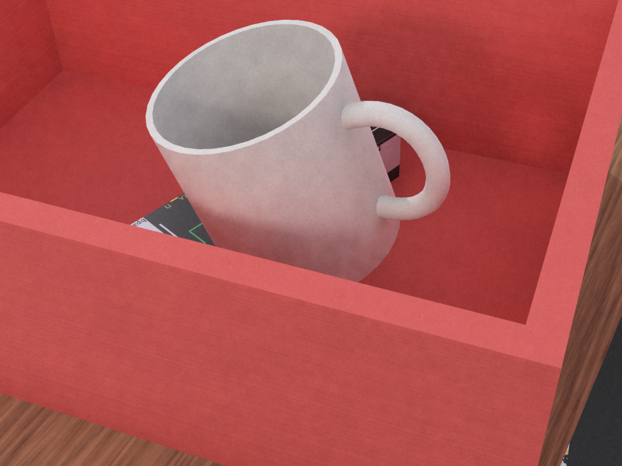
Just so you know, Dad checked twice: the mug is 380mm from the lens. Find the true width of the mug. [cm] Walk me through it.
Distance = 38.0 cm (given)
Endpoints: (207, 231), (356, 89)
Size in pixels = √((356 - 207)² + (231 - 89)²) = 206 px
Focal length ≈ 910 px
True size = distance · size in pixels / focal length = 38.0 · 206 / 910 = 8.6 cm
